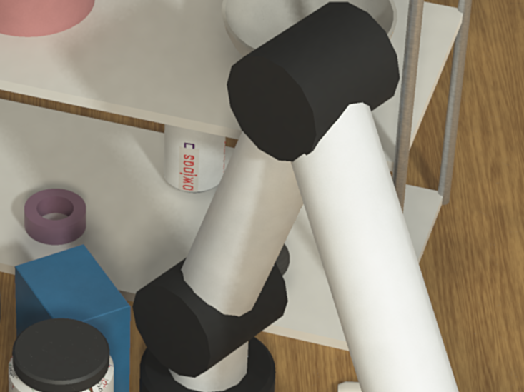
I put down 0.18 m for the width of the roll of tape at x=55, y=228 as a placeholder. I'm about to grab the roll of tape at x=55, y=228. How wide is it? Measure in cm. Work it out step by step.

Distance ≈ 236.5 cm
Edge pixels: (24, 216), (86, 216)
Size in pixels = 86 - 24 = 62 px
Focal length ≈ 2770 px
True size = distance × size in pixels / focal length = 236.5 × 62 / 2770 = 5.3 cm
